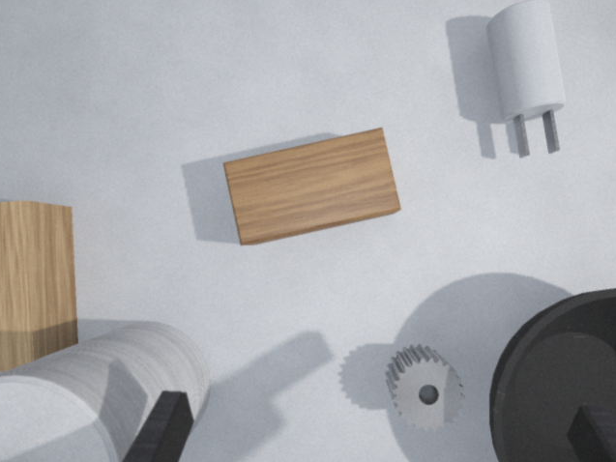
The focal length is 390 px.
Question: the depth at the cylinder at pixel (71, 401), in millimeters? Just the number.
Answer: 106

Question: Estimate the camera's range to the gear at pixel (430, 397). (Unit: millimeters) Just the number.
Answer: 156

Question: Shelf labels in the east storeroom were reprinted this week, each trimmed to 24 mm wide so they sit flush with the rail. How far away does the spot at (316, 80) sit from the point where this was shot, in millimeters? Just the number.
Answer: 181

